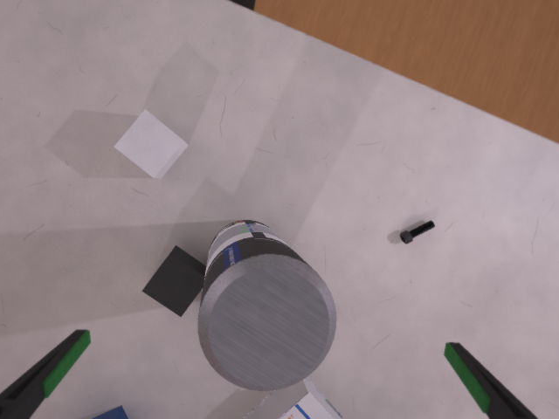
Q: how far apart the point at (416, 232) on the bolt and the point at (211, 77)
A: around 0.184 m
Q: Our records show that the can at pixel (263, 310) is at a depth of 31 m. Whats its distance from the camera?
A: 31 m can't be right. It looks like about 0.138 m.
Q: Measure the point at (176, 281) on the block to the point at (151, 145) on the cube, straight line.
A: around 0.086 m
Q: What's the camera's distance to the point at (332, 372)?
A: around 0.288 m
